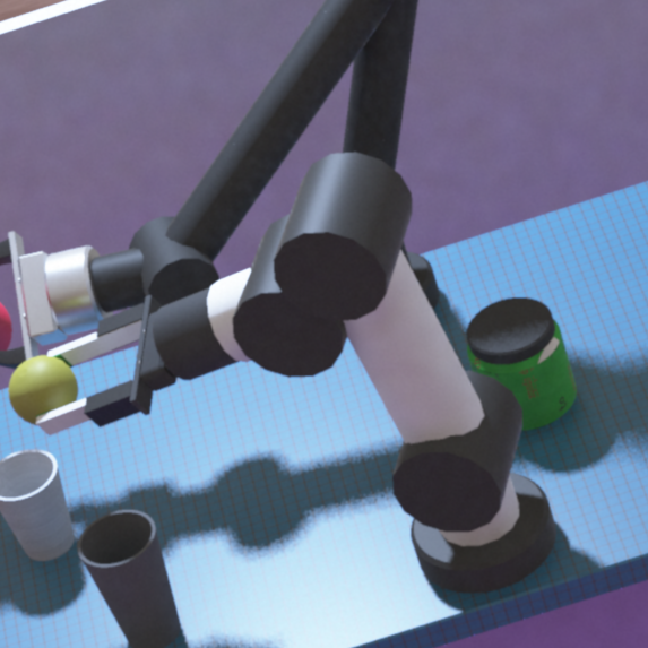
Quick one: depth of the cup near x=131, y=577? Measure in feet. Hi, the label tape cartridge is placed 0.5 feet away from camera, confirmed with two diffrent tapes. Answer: 9.5
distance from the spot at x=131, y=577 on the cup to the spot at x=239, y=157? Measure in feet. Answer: 1.3
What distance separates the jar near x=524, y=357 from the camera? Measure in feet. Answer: 9.8
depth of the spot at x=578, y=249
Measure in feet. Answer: 10.6
